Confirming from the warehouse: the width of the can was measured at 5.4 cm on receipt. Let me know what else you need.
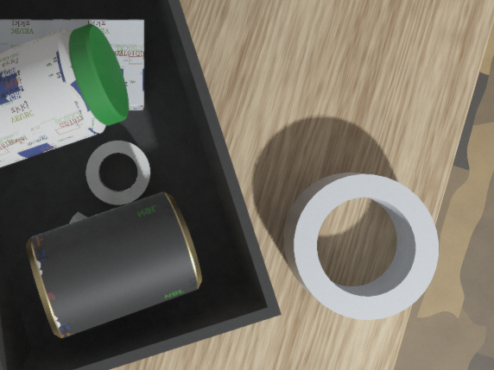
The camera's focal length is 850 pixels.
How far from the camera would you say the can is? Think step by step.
Actual span ~ 5.4 cm (as stated)
Edges: (97, 214), (131, 312)
Span in the image = sqrt((131 - 97)**2 + (312 - 214)**2) = 104 px
Depth = focal length * actual span / span in the image = 850 * 5.4 / 104 = 44.1 cm
